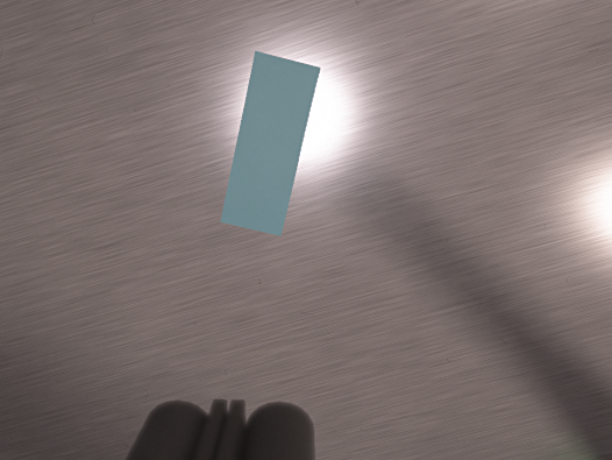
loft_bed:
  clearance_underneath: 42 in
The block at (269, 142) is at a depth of 11.4 in.
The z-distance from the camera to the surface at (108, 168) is 12.6 in.
